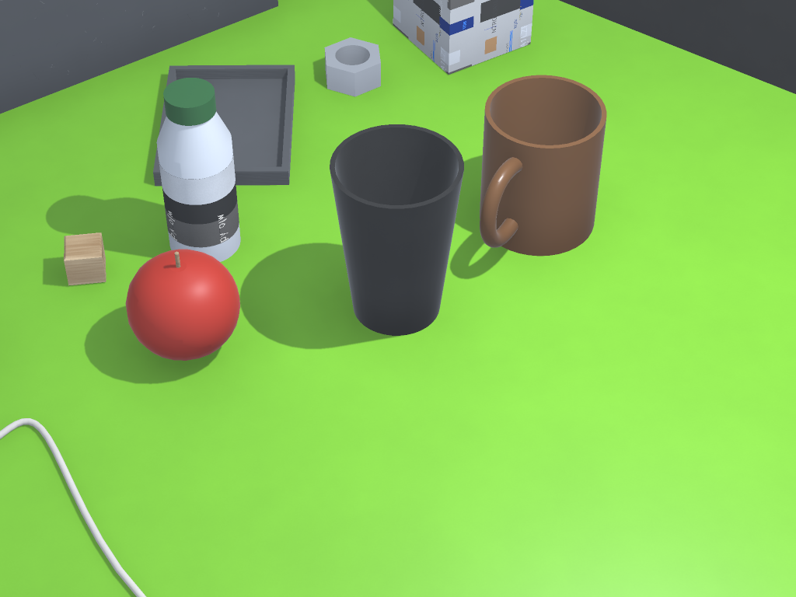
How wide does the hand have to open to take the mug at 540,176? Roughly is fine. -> 7 centimetres.
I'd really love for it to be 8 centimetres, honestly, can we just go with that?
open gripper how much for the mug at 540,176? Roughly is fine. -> 7 centimetres.
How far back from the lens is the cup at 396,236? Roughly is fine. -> 88 centimetres.
